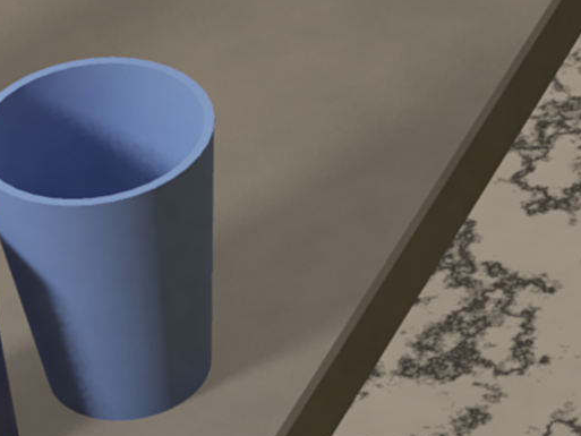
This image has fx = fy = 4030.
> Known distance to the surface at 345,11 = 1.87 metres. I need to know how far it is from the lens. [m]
1.87 metres
